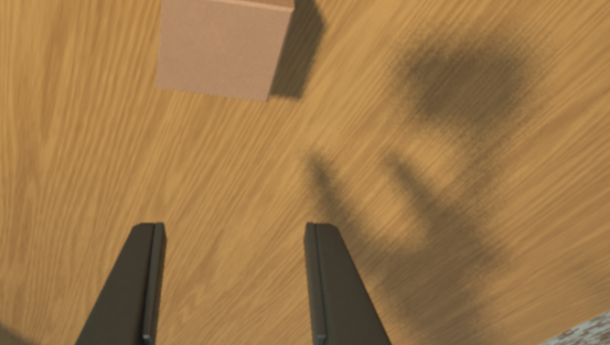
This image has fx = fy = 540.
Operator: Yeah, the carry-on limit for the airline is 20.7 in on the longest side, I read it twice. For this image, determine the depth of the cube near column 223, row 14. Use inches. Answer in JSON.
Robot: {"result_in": 7.6}
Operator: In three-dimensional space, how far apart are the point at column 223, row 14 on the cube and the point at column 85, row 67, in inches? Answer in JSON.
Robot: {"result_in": 4.3}
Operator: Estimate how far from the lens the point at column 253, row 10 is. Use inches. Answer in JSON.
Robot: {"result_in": 7.6}
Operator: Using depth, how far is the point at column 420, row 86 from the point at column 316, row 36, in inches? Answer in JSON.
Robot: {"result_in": 2.7}
